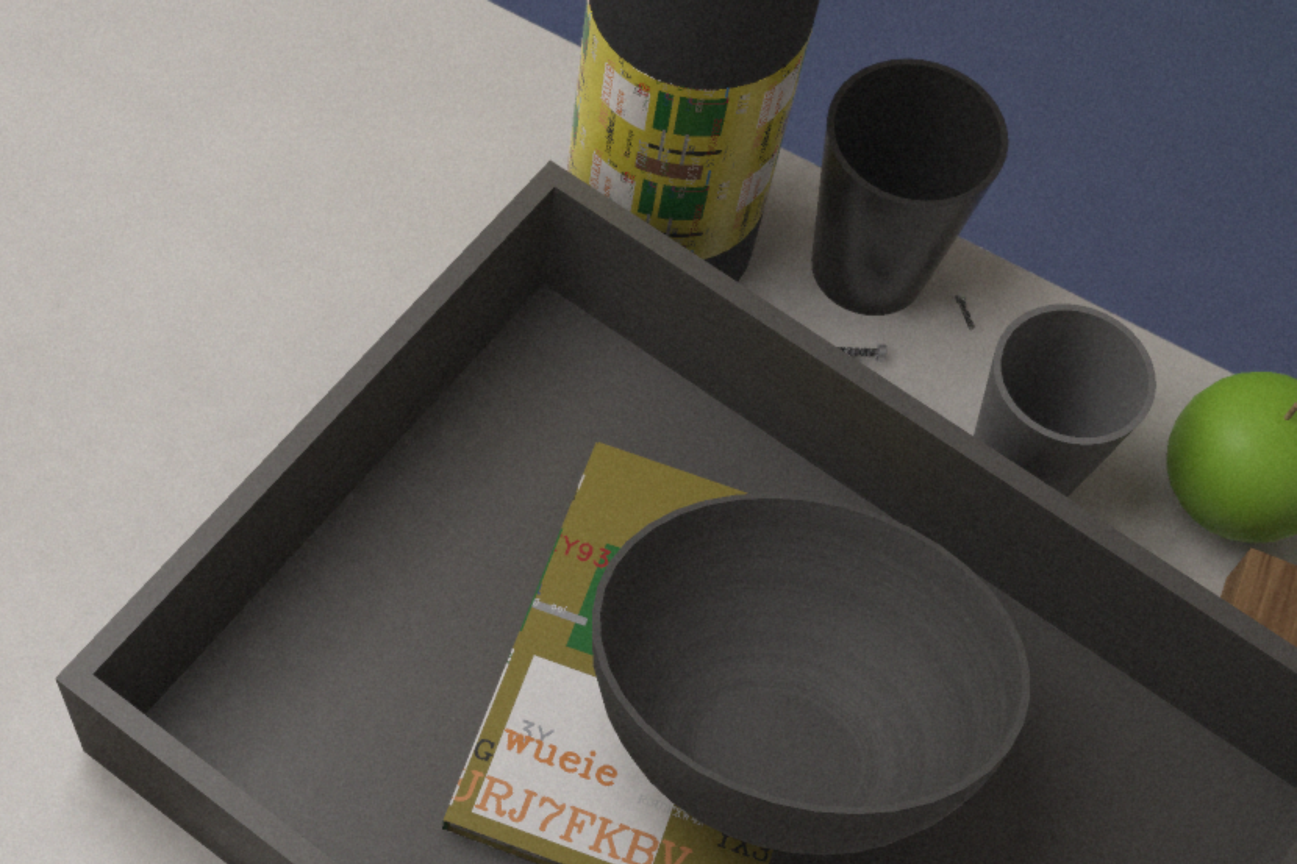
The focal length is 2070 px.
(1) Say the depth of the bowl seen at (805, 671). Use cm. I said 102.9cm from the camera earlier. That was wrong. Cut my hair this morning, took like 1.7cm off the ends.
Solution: around 83.2cm
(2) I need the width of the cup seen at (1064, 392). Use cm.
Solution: around 6.4cm
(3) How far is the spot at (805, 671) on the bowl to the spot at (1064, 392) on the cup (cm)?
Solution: around 16.9cm
